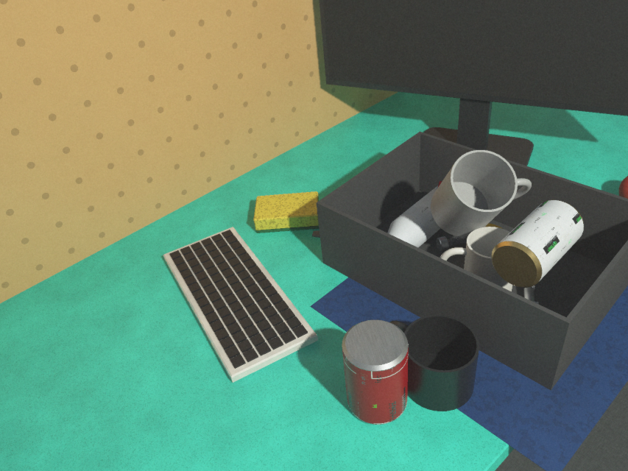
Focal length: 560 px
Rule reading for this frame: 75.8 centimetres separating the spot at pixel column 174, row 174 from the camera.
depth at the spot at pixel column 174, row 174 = 75.8 centimetres
